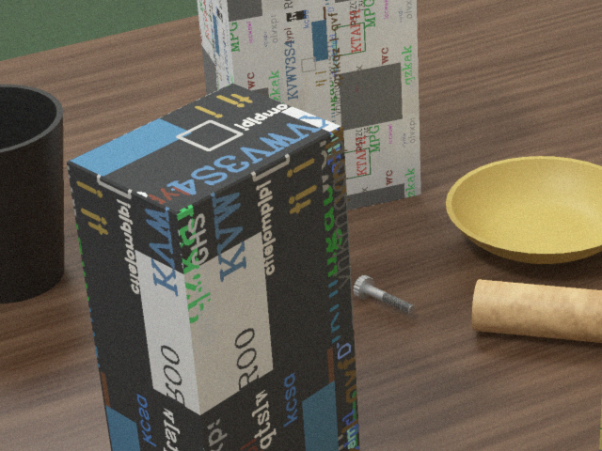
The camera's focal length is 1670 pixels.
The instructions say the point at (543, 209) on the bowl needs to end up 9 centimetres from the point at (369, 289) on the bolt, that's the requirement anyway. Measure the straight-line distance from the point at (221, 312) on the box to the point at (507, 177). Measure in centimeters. Around 32 centimetres
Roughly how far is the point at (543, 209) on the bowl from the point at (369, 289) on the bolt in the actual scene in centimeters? Around 12.4 centimetres
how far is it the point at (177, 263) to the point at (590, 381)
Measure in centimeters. Around 24.8 centimetres
